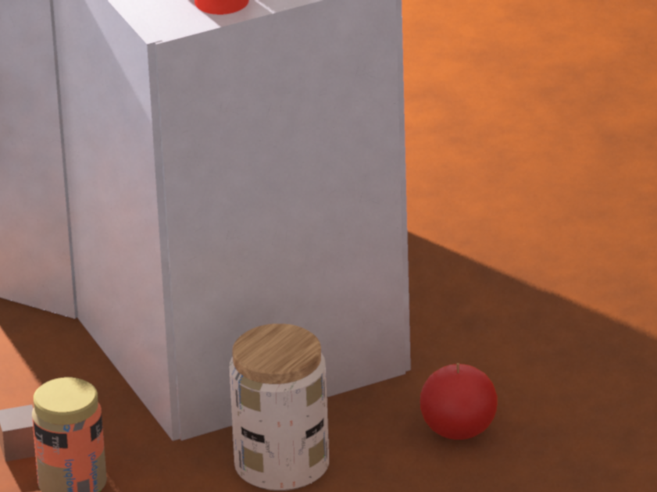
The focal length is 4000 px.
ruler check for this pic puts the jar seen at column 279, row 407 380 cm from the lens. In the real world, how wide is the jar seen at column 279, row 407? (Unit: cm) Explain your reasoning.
Distance from the camera ≈ 380.0 cm (your figure)
Edge pixels: (231, 409), (327, 405)
Span in pixels = √((327 − 231)² + (409 − 405)²) = 96 px
Physical span = distance from the camera × span in pixels / focal length = 380.0 × 96 / 4000 = 9.1 cm
